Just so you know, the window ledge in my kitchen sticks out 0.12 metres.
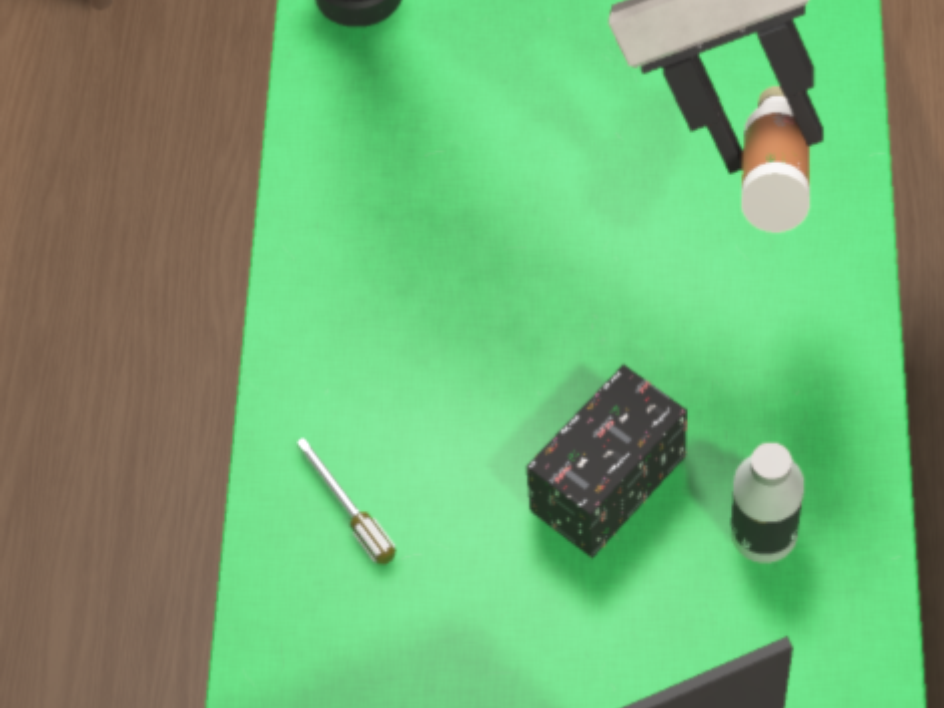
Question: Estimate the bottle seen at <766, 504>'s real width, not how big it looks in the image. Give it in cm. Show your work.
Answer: Depth ≈ 180.0 cm
Opposite edges: (732, 499), (800, 506)
Apparent span = √((800 - 732)² + (506 - 499)²) = 68 px
Focal length ≈ 2370 px
Physical span = depth · apparent span / focal length = 180.0 · 68 / 2370 = 5.2 cm
